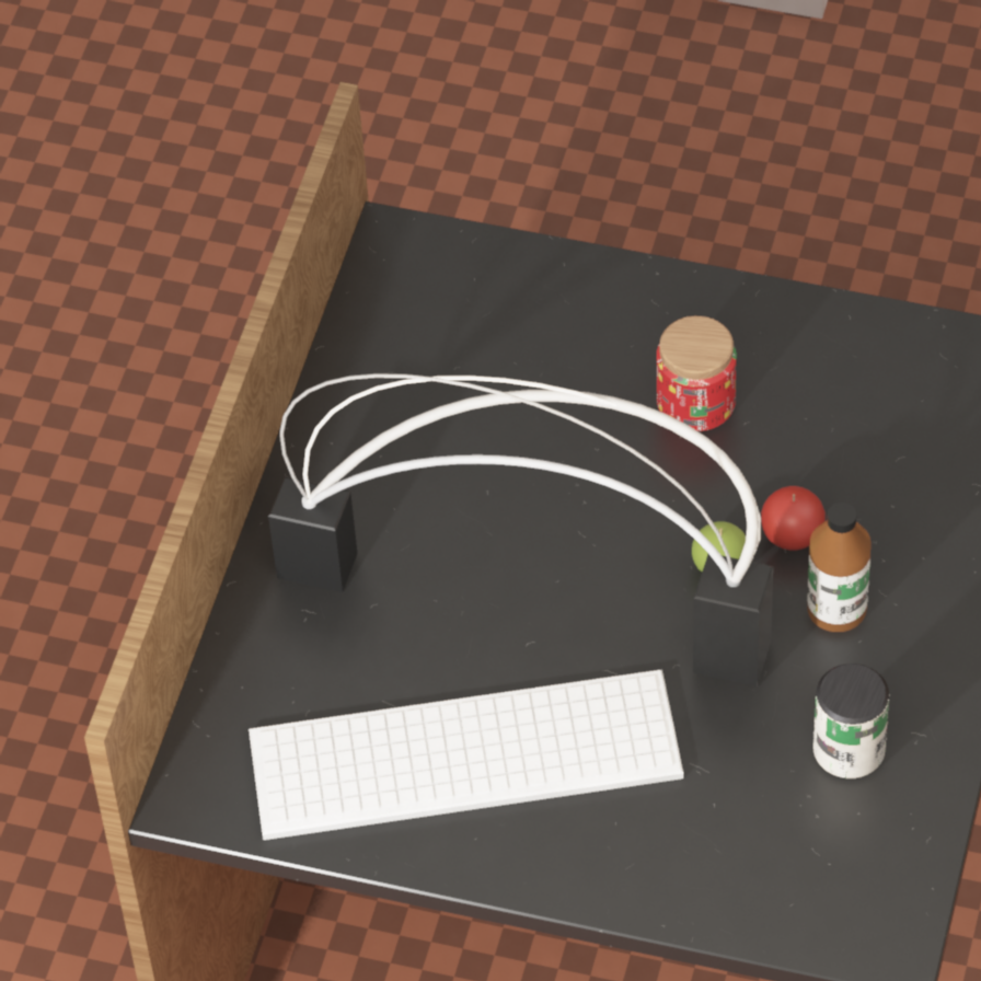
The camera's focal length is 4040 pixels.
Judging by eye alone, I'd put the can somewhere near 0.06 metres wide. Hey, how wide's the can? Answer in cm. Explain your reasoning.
Distance from the camera ~ 409.5 cm
Endpoints: (814, 719), (885, 722)
Apparent size = sqrt((885 - 814)**2 + (722 - 719)**2) = 71 px
Actual size = distance from the camera * apparent size / focal length = 409.5 * 71 / 4040 = 7.2 cm
